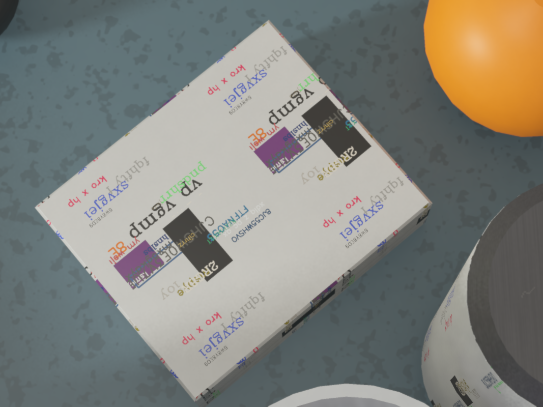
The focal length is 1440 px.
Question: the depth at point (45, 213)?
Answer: 0.42 metres

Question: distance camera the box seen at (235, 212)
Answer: 0.42 metres

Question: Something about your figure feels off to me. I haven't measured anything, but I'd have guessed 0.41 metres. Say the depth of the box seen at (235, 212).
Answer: 0.42 metres

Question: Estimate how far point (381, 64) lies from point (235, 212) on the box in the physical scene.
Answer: 0.08 metres

